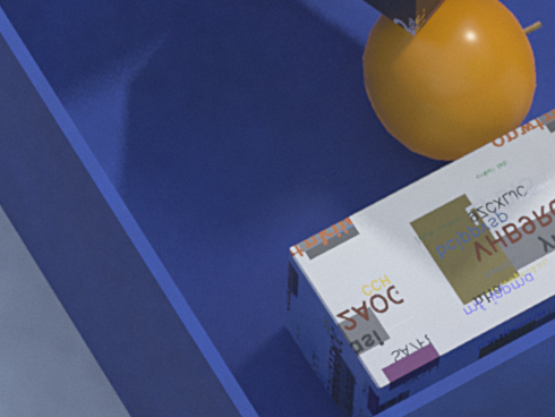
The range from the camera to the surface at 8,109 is 1.67 meters.
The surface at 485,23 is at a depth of 1.74 meters.
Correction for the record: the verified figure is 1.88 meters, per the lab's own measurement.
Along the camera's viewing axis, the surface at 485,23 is 1.88 meters out.
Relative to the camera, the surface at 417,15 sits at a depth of 1.86 meters.
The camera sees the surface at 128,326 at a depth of 1.8 meters.
